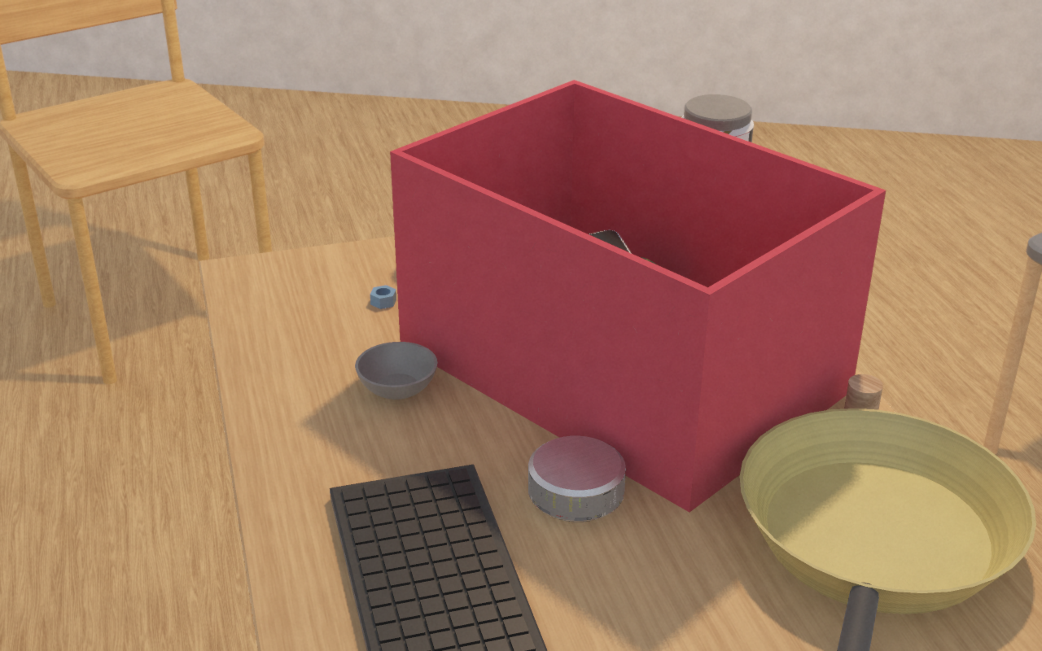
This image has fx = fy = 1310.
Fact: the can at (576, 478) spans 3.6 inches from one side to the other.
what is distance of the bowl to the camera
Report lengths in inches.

57.5

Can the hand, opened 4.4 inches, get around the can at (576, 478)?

yep

